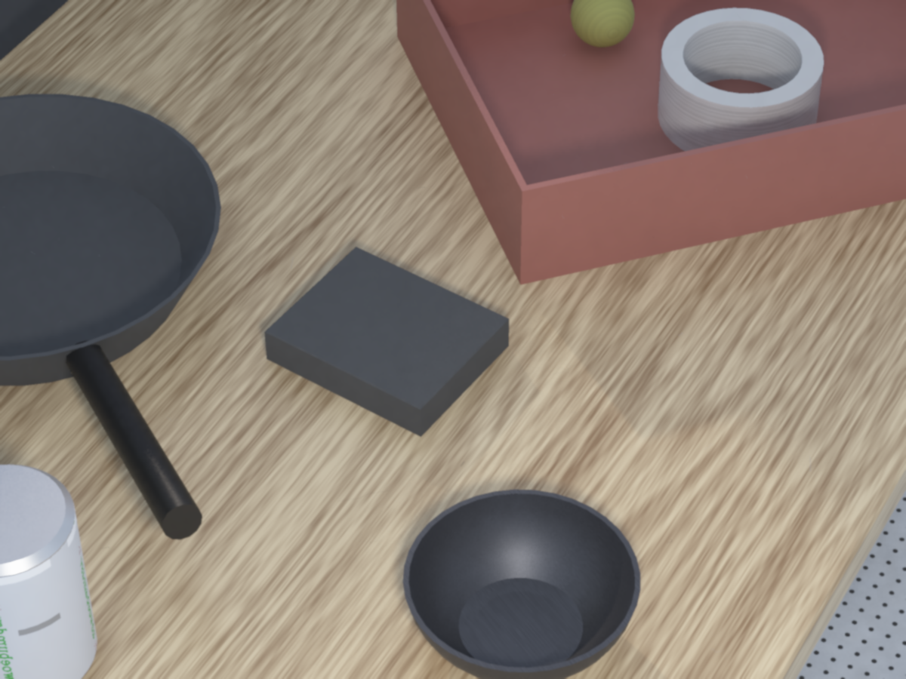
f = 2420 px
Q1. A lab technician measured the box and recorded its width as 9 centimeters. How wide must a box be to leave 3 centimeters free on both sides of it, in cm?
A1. 15

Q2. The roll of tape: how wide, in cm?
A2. 8

